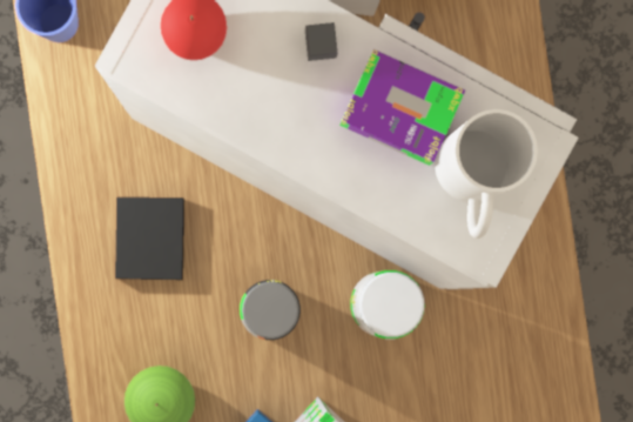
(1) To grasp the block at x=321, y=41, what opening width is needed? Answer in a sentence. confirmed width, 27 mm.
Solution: The width across the block at x=321, y=41 works out to 27 mm.
